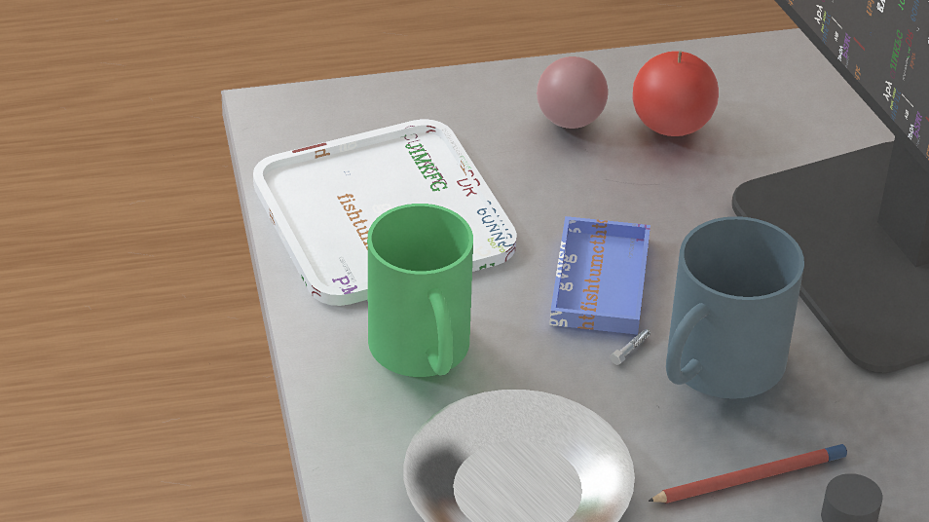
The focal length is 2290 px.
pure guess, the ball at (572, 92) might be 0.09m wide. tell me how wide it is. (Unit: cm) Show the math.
Distance from the camera ≈ 180.5 cm
Endpoints: (537, 92), (608, 92)
Apparent size = 608 - 537 = 71 px
Physical size = distance from the camera * apparent size / focal length = 180.5 * 71 / 2290 = 5.6 cm
